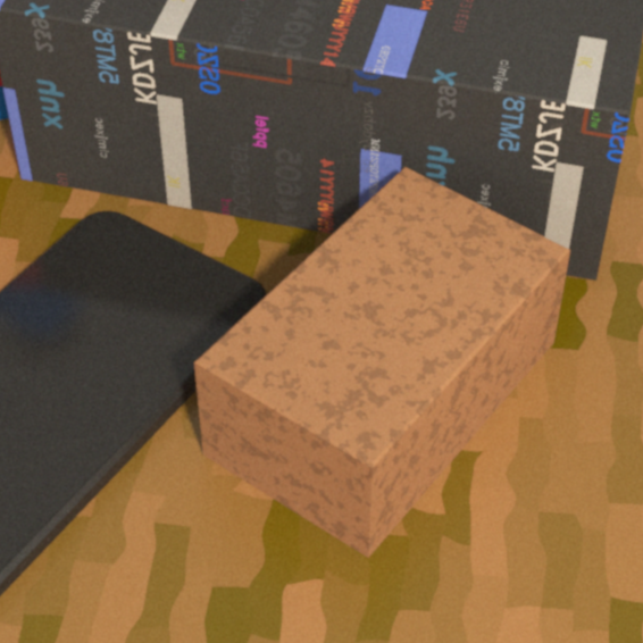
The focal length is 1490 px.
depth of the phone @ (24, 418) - 44.6 centimeters
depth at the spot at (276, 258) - 50.3 centimeters
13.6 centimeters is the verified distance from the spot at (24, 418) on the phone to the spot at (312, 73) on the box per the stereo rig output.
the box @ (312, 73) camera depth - 45.9 centimeters
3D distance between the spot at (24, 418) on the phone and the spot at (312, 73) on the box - 13.6 centimeters
